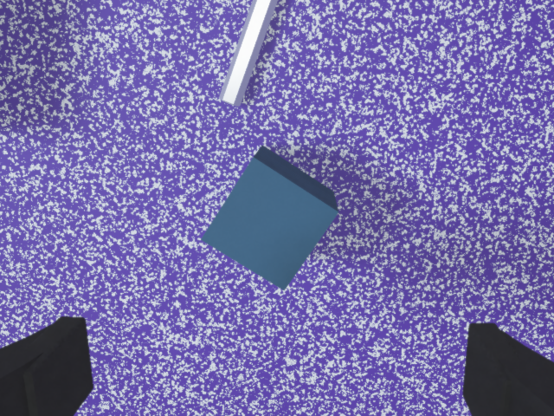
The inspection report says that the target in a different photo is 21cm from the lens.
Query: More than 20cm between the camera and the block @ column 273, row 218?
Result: No.
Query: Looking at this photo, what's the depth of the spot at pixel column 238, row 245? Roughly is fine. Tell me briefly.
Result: It's roughly 17cm from the lens.
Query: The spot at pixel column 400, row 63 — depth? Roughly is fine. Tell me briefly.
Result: Approximately 18cm.
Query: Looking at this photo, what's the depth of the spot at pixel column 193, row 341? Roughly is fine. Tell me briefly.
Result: That's 21cm.
